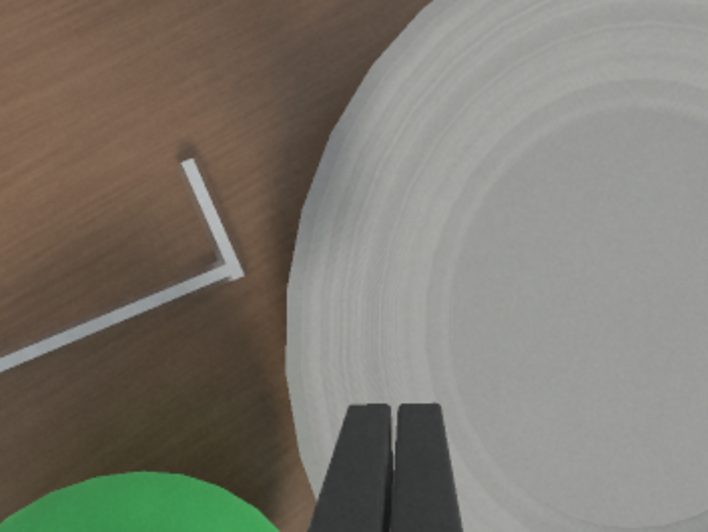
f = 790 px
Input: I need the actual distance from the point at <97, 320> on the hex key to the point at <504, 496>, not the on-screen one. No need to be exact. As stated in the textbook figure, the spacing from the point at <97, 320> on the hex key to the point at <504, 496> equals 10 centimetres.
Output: 10 centimetres
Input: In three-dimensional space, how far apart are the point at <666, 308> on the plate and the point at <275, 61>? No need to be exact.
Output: 11 centimetres
